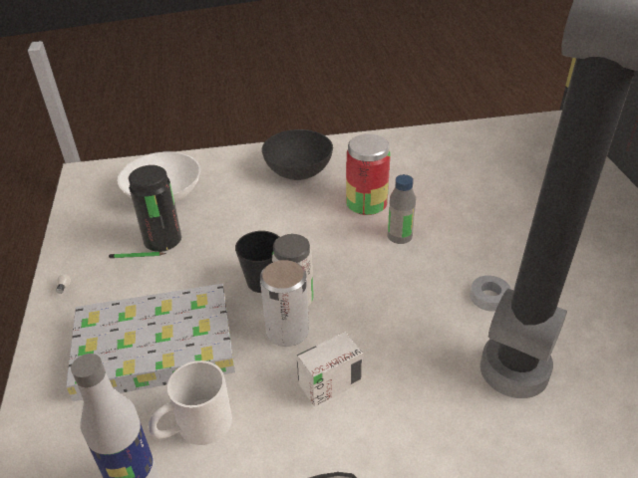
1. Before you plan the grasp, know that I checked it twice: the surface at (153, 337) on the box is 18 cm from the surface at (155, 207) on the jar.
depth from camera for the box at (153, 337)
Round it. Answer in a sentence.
The camera is 70 cm from the box at (153, 337).
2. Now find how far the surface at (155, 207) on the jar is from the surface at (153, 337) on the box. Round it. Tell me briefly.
18 cm
